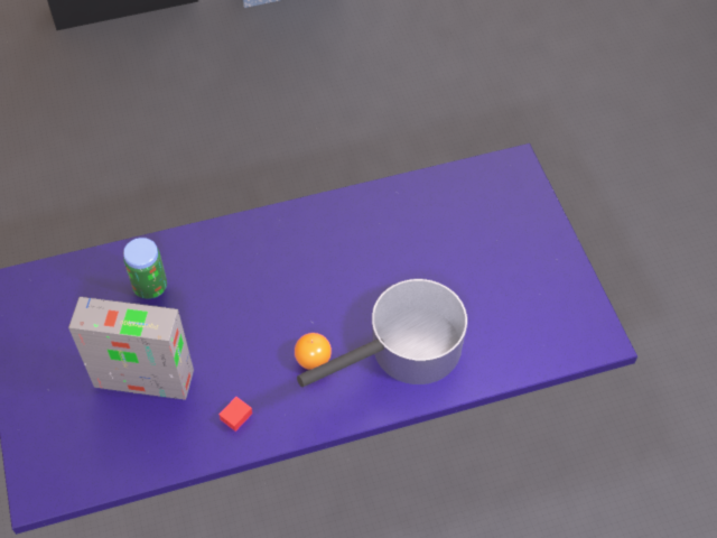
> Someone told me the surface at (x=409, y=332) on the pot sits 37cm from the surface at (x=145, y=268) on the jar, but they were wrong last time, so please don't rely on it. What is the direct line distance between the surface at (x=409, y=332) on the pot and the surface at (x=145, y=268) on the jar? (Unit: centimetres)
50cm
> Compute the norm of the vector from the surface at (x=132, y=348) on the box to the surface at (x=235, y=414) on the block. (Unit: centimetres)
23cm
